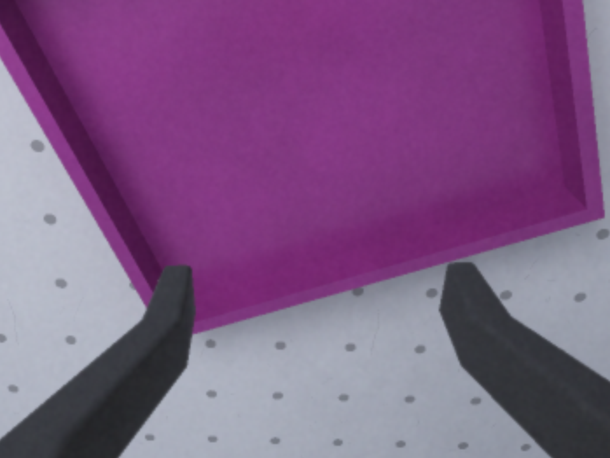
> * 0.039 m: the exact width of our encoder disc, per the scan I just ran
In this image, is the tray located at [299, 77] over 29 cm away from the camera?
No
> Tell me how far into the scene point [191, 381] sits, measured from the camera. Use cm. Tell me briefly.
Roughly 27.3 cm.
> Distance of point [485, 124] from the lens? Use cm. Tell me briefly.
It's about 21.2 cm away.
